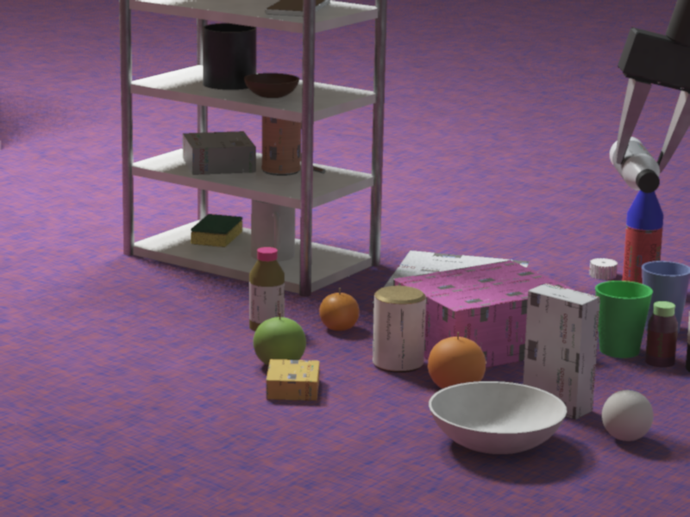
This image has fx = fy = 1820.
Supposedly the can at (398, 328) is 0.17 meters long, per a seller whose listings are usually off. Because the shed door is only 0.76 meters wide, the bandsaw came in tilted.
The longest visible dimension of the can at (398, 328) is 0.12 meters.
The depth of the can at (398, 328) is 2.59 meters.
